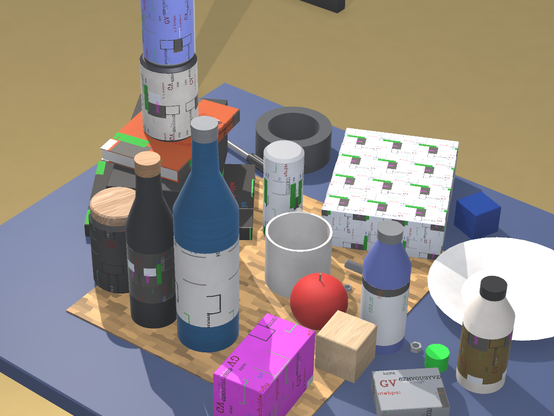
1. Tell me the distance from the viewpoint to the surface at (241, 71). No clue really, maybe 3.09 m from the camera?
About 3.69 m from the camera.
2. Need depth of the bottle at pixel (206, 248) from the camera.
Looks like 1.48 m.
